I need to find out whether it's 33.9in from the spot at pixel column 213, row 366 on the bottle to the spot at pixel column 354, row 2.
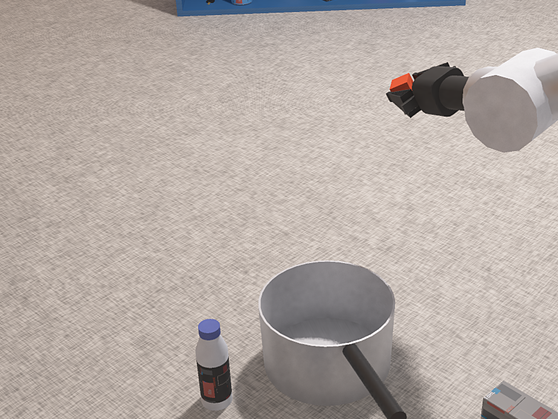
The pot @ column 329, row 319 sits 53.2in from the camera.
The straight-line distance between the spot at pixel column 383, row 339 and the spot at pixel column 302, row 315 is 7.9in.
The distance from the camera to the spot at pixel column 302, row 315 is 52.9in.
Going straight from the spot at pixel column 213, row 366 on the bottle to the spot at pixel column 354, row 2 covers 69.1in.
